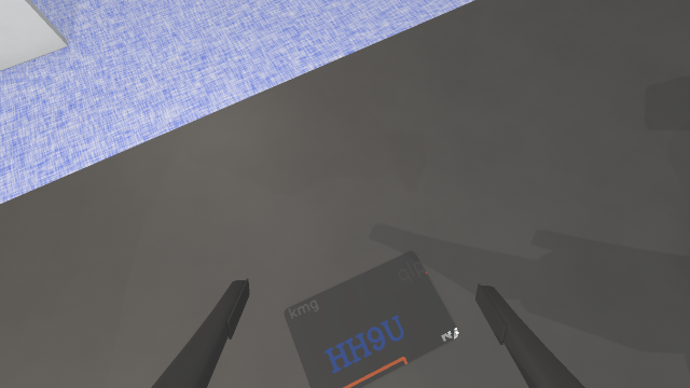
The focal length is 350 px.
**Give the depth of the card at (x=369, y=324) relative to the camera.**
Roughly 198 millimeters.

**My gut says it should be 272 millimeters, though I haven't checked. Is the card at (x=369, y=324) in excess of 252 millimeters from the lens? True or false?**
False.

